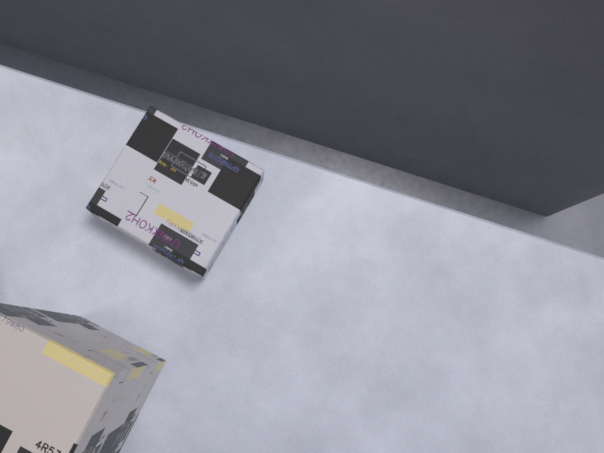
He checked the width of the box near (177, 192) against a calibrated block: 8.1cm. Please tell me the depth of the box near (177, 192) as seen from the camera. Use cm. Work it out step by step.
True size ≈ 8.1 cm (as stated)
Edge pixels: (118, 157), (235, 226)
Size in pixels = √((235 - 118)² + (226 - 157)²) = 136 px
Focal length ≈ 670 px
Depth = focal length · true size / size in pixels = 670 · 8.1 / 136 = 39.9 cm
